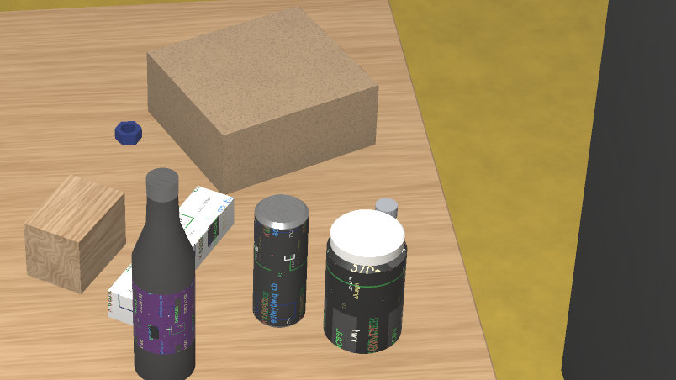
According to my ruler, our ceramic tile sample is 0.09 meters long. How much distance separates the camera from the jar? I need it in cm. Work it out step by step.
True size ≈ 14.3 cm
Endpoints: (362, 353), (368, 210)
Apparent size = √((368 − 362)² + (353 − 210)²) = 143 px
Focal length ≈ 2400 px
Depth = focal length × true size / apparent size = 2400 × 14.3 / 143 = 240.0 cm
